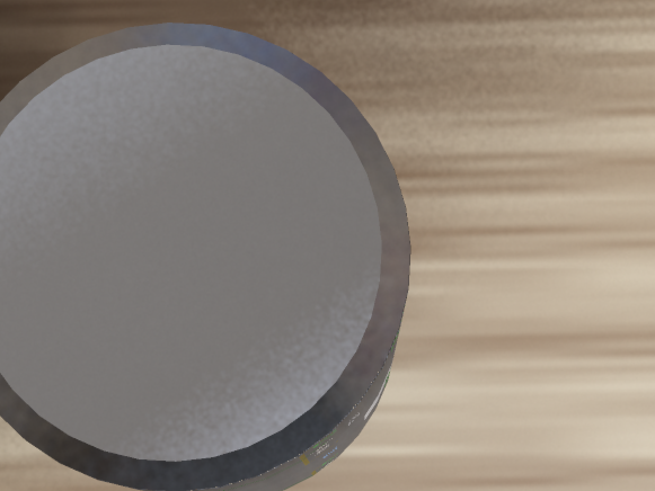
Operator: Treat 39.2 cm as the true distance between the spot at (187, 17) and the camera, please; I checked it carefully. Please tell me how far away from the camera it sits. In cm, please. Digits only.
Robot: 39.2
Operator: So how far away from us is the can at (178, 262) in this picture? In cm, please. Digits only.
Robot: 27.9
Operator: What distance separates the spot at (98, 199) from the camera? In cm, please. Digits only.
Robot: 28.1
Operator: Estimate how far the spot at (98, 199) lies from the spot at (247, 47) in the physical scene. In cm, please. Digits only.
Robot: 2.6
